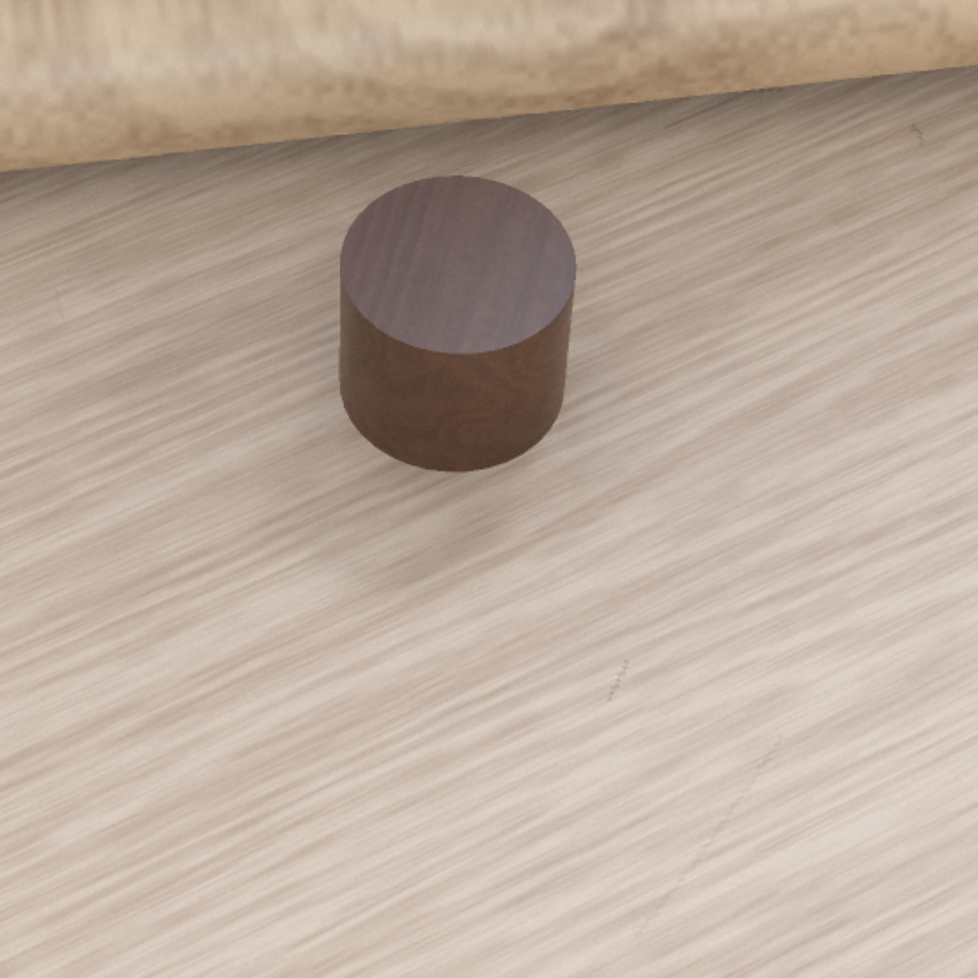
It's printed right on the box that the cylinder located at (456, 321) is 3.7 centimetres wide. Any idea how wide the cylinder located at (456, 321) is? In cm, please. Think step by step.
Actual span ~ 3.7 cm (from the question)
Answer: 3.7 cm
